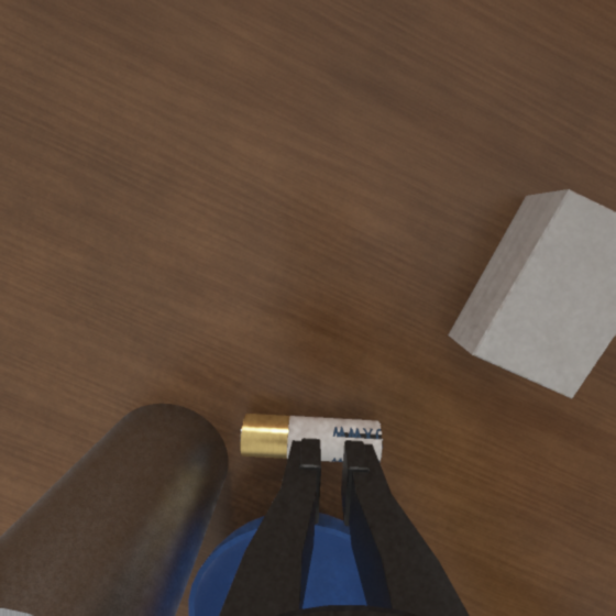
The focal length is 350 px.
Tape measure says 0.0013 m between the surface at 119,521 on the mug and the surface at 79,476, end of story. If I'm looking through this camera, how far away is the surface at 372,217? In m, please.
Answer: 0.166 m
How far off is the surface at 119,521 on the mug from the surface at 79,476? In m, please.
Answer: That 0.0013 m doesn't fit this picture. I'd estimate 0.03 m.
